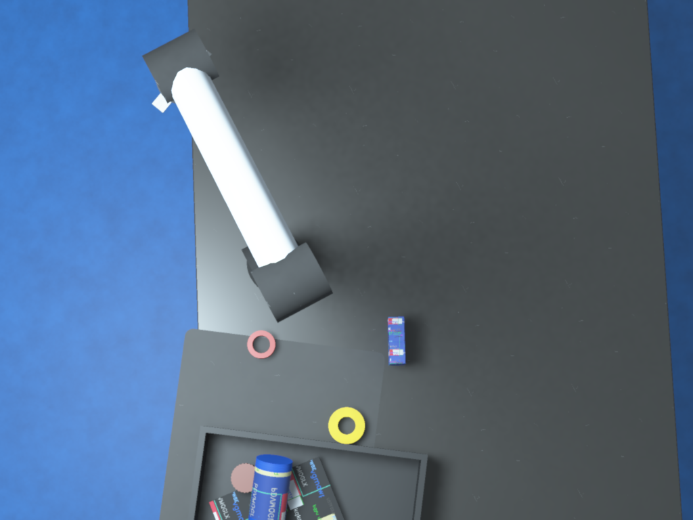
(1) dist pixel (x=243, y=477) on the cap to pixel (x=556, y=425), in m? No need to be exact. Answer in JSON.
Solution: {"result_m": 0.6}
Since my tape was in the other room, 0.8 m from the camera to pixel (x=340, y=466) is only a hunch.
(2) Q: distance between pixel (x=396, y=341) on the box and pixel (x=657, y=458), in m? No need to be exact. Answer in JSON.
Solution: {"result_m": 0.5}
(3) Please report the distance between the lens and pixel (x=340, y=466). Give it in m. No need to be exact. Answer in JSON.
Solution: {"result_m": 2.7}
